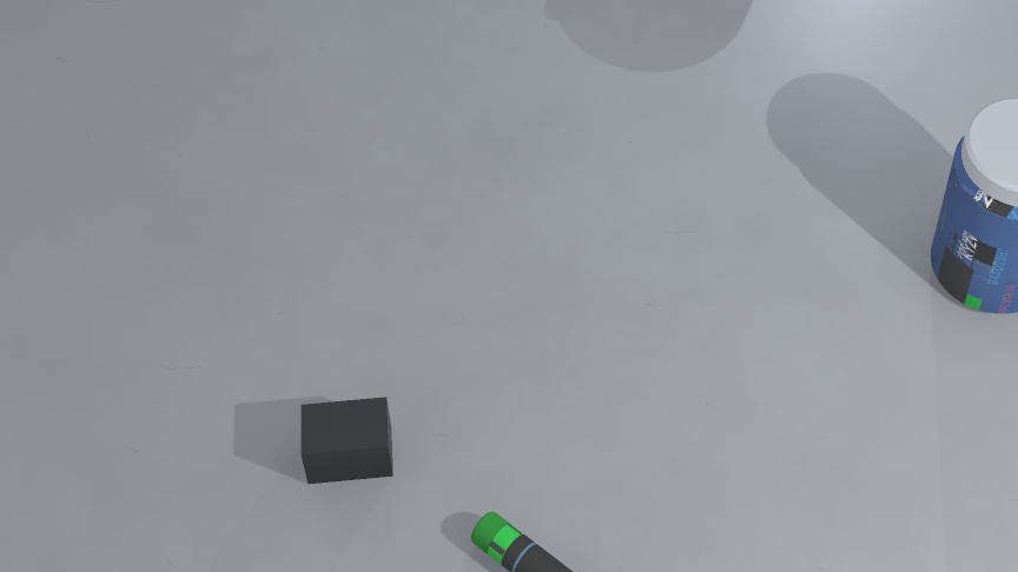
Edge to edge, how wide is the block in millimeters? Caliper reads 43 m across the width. About 43 millimetres, going by the photo. Is 43 m a typo?
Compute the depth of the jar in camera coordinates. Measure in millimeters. 861 millimetres
